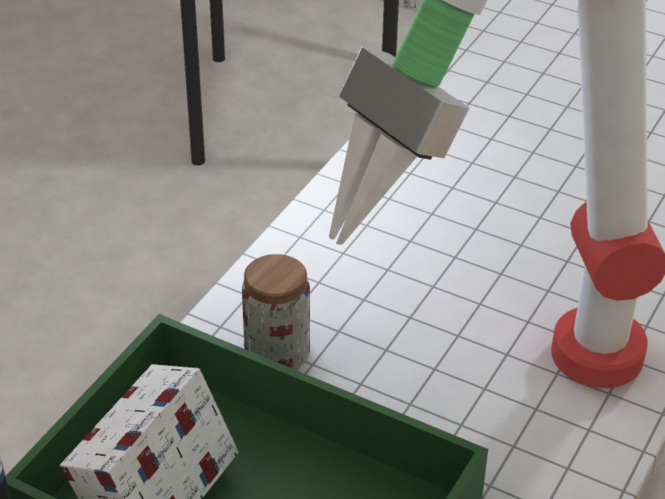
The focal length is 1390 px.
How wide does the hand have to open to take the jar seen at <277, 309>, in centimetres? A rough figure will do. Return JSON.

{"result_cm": 7}

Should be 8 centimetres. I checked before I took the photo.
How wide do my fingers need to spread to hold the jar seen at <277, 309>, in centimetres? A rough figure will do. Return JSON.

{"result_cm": 8}

